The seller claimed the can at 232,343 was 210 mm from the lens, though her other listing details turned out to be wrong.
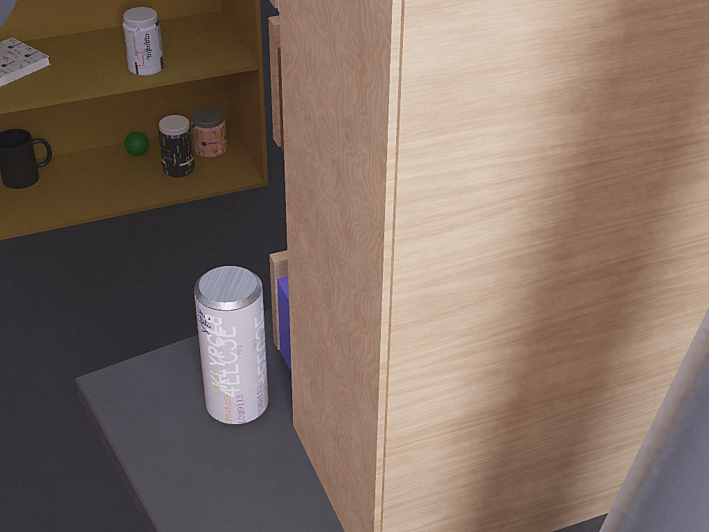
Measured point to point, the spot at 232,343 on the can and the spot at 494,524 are 242 mm apart.
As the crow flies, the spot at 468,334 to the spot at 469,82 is 176 mm.
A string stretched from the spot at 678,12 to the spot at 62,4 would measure 1982 mm.
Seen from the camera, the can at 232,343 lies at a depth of 868 mm.
